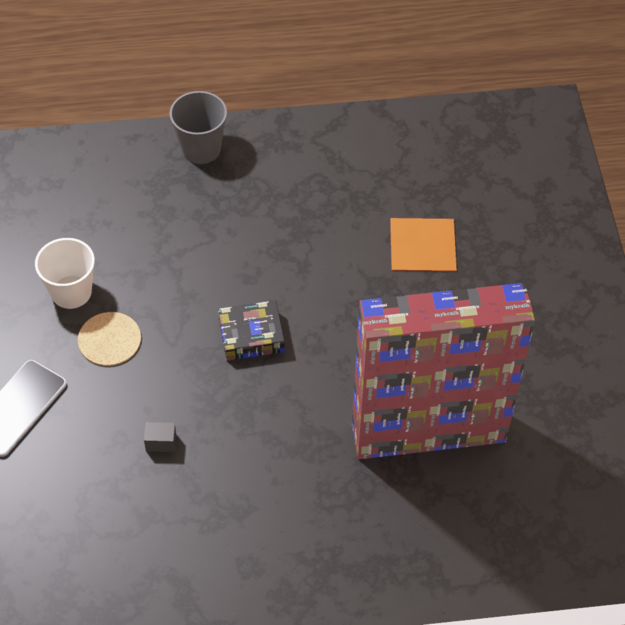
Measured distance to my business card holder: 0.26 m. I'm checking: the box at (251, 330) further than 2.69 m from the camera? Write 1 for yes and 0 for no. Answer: 0
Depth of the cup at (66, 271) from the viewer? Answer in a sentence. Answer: Measured from the camera, the cup at (66, 271) is 2.18 m away.
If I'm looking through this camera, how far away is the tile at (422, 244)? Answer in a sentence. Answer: In camera coordinates, the tile at (422, 244) has a depth of 2.22 m.
